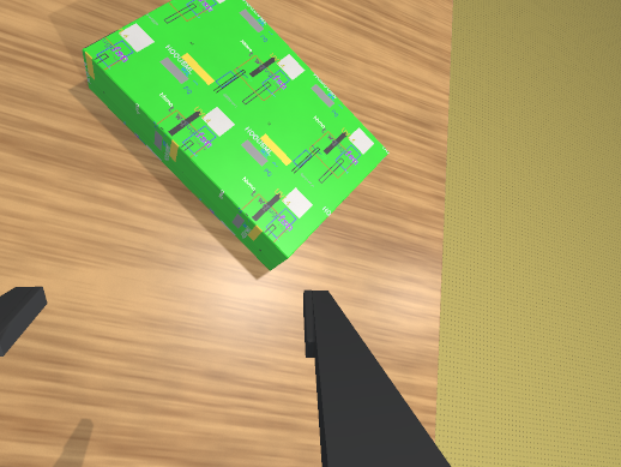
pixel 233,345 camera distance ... 0.368 metres.
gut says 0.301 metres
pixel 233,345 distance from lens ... 0.368 metres.
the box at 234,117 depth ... 0.365 metres.
